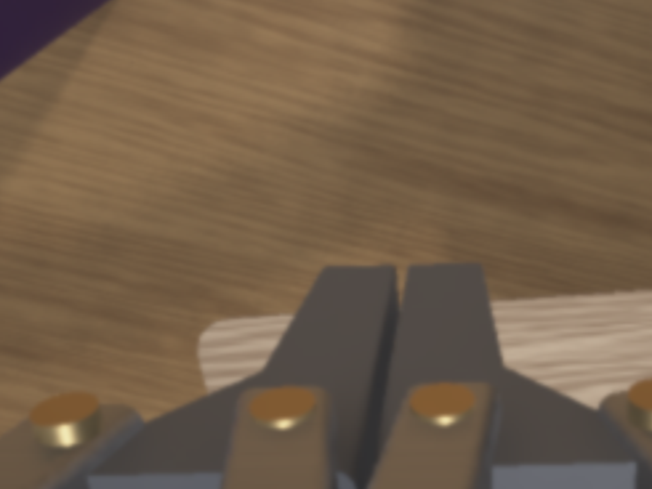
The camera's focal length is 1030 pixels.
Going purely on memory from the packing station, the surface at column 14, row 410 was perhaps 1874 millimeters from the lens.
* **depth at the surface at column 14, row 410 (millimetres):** 1428
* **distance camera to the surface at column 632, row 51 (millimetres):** 1084
